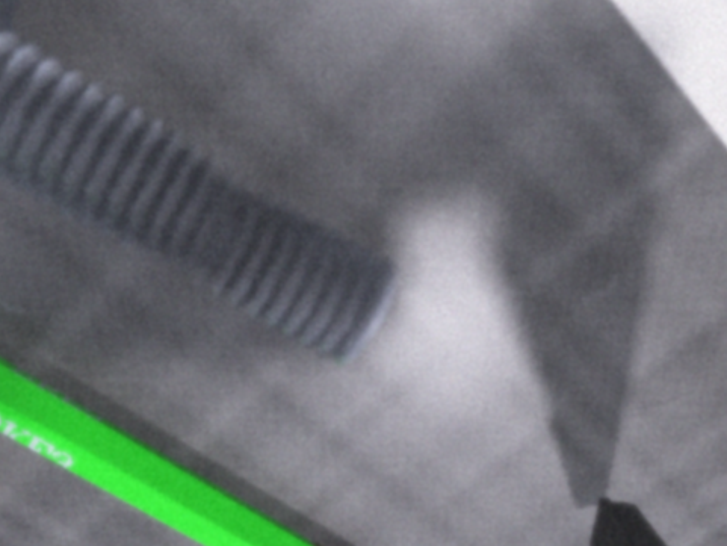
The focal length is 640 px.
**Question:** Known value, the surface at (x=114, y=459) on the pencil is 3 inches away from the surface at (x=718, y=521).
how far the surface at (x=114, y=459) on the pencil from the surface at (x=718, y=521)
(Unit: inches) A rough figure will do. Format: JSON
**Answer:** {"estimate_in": 3}

